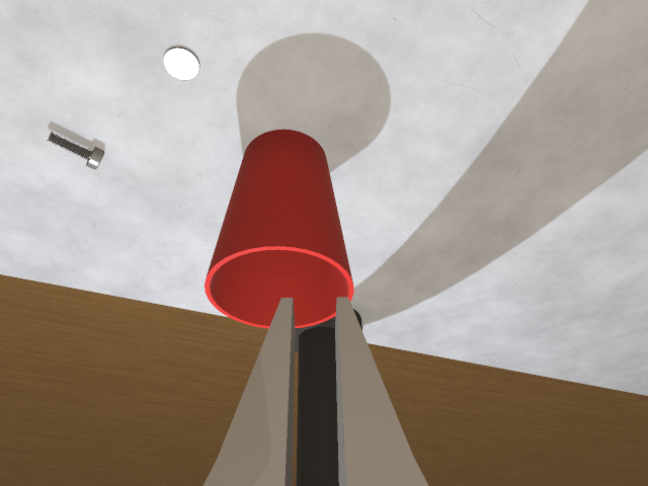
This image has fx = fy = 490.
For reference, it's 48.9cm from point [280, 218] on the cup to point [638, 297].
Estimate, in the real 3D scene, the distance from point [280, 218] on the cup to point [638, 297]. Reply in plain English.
48.9cm
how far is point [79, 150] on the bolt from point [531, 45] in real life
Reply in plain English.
33.5cm
